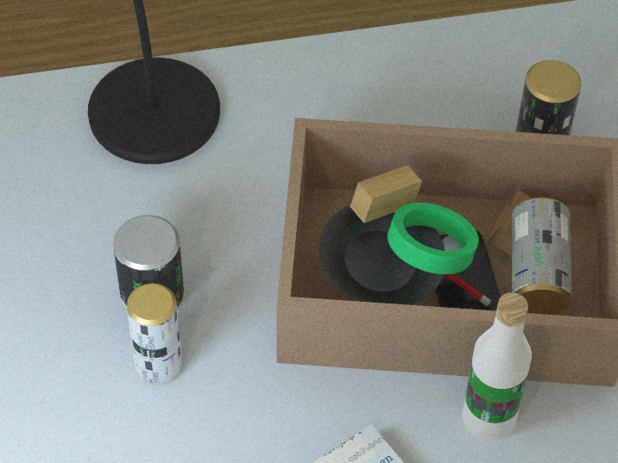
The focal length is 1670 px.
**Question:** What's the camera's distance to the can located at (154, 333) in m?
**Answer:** 1.78m

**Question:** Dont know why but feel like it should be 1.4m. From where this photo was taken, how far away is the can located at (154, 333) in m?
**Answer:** 1.78m

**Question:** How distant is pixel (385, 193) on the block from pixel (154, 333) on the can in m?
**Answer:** 0.3m

